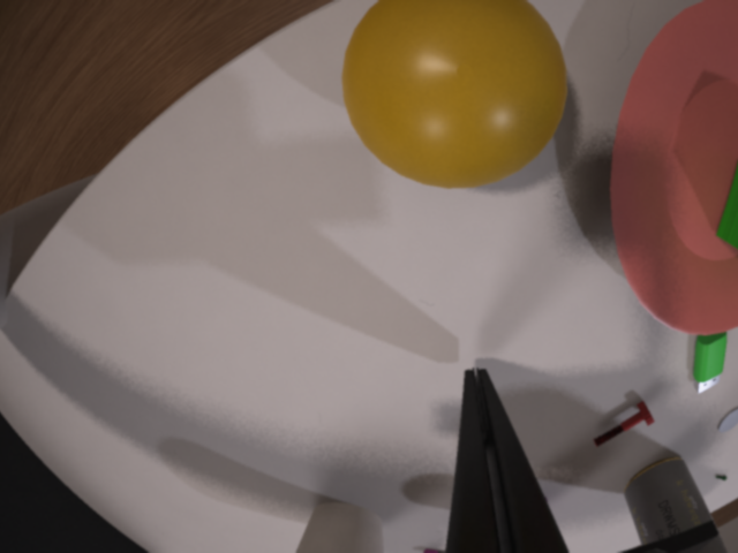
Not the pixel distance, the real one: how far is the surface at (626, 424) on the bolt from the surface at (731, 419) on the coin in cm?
11 cm.
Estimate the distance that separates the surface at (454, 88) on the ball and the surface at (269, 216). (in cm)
10 cm.
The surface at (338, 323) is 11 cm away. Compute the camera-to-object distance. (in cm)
11 cm.
